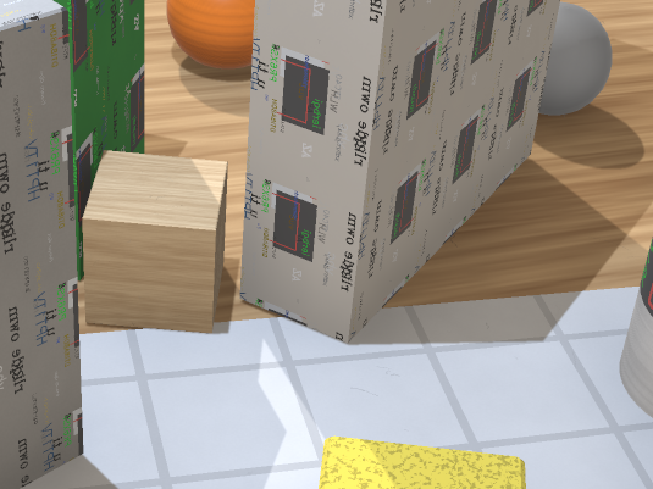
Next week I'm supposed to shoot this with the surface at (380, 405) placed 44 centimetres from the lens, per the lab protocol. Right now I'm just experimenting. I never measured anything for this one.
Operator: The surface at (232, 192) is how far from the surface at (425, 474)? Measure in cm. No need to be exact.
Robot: 23 centimetres
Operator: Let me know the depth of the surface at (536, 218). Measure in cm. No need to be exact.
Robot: 67 centimetres
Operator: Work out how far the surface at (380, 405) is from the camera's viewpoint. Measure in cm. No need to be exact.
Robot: 55 centimetres
